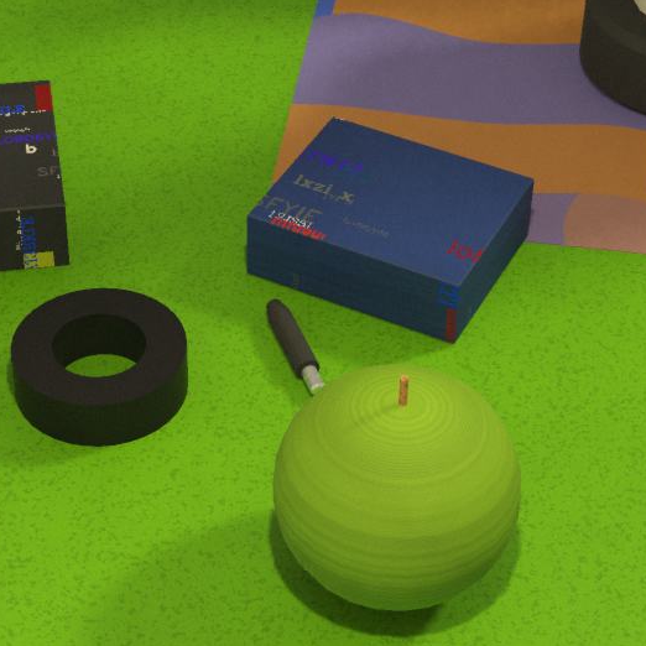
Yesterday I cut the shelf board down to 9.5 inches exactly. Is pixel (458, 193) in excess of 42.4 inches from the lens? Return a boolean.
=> false
